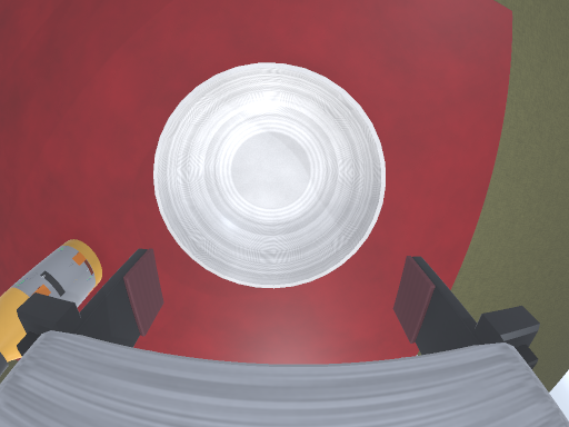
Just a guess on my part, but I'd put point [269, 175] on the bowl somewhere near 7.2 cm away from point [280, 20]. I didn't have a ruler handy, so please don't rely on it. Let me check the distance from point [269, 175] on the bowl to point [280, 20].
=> 12 cm.
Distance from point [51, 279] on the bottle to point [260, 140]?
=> 22 cm.
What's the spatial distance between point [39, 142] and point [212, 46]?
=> 20.5 cm.
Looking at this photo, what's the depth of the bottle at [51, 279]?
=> 18.4 cm.
